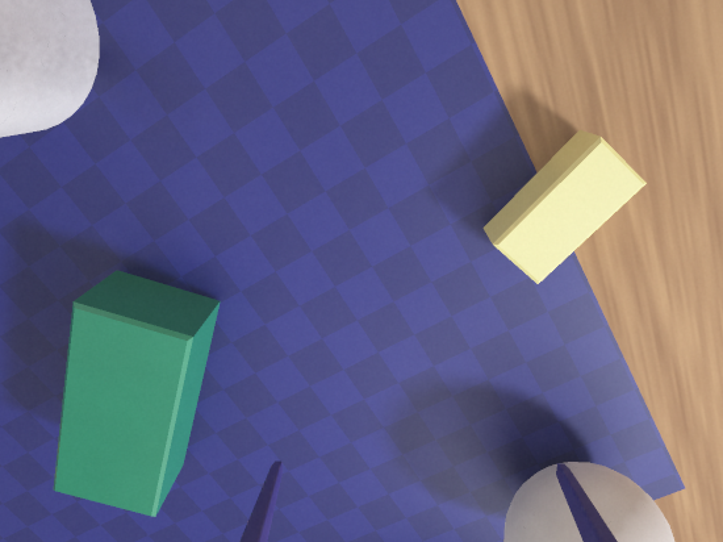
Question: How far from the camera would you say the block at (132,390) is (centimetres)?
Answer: 19.6

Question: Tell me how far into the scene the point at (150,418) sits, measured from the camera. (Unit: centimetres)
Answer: 20

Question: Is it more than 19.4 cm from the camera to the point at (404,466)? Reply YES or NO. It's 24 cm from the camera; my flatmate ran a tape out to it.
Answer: YES

